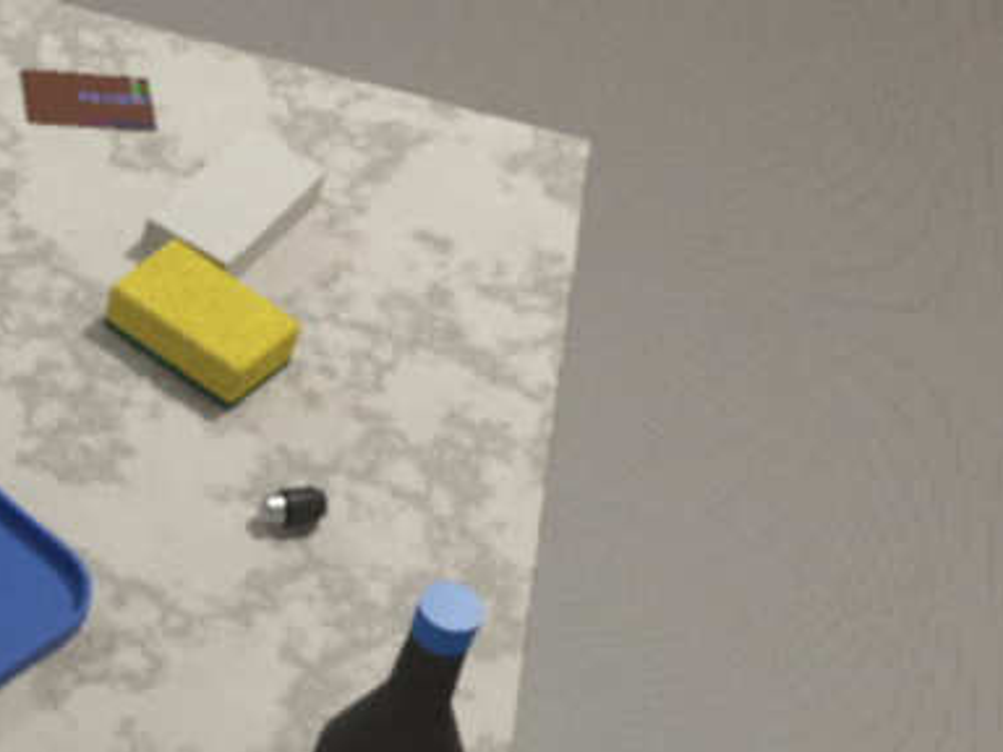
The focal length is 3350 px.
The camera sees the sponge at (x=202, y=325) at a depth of 6.6 ft.
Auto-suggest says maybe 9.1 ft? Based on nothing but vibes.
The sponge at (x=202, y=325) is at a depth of 6.6 ft.
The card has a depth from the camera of 7.2 ft.
